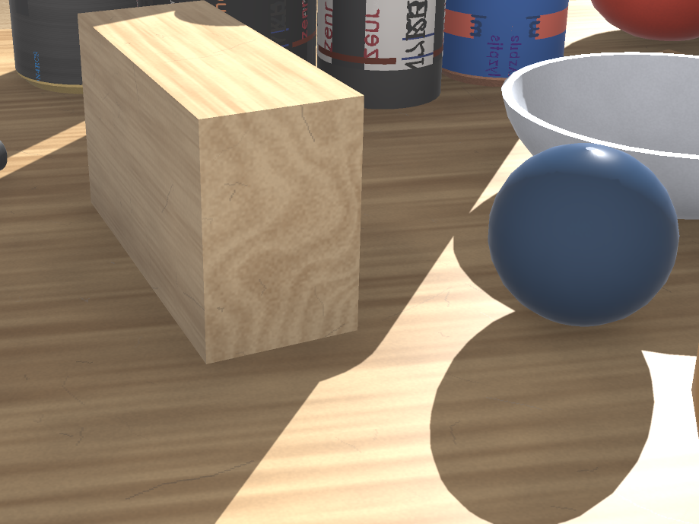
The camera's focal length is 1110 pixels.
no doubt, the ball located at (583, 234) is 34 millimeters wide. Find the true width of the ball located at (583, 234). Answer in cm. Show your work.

Real span = 3.4 cm (given)
Answer: 3.4 cm
